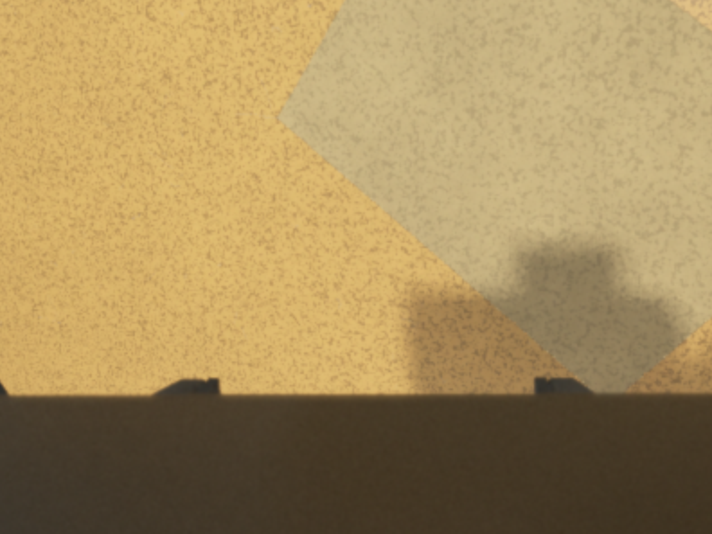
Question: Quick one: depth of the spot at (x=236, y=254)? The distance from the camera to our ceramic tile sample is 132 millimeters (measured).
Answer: Approx. 426 millimeters.

